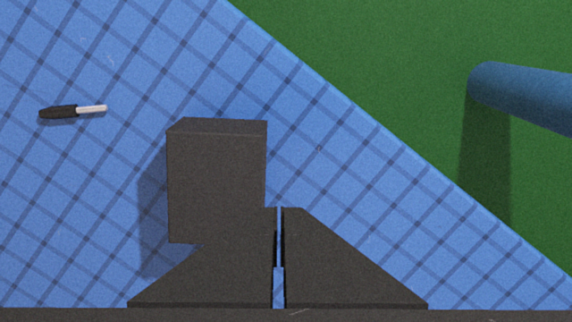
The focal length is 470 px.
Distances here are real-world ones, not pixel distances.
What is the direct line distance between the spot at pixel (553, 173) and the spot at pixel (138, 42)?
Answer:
Straight line: 105.3 centimetres.
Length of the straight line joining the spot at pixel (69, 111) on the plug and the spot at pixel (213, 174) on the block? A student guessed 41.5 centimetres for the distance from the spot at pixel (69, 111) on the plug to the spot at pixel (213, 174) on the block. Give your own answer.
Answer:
Roughly 9.7 centimetres.
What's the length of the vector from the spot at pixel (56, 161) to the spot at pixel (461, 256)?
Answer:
I get 25.7 centimetres.
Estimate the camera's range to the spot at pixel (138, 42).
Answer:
The depth is 26.4 centimetres.
